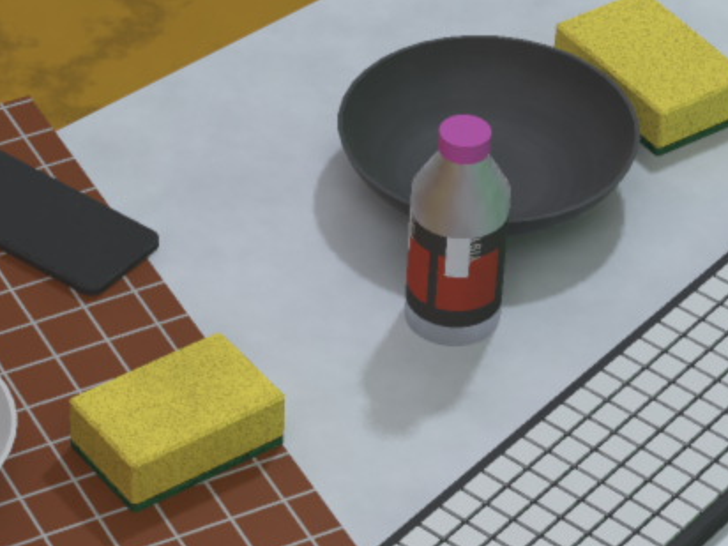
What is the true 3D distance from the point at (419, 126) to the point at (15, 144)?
About 0.26m.

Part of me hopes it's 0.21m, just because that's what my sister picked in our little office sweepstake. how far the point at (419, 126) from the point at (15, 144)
About 0.26m.

